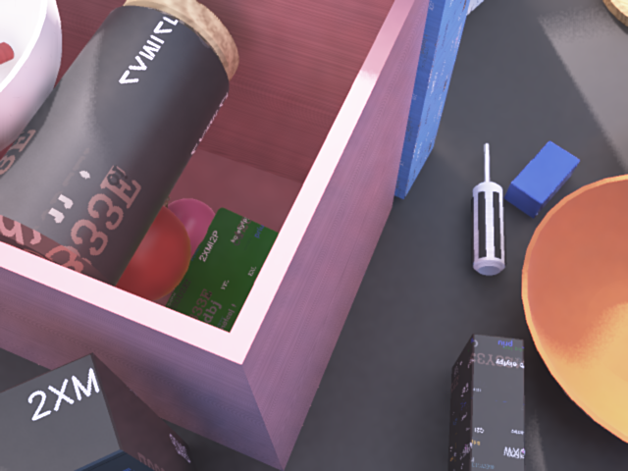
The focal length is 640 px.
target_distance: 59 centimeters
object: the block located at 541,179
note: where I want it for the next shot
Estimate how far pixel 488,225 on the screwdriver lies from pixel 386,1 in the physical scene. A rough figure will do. 19 centimeters
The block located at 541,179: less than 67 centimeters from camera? Yes
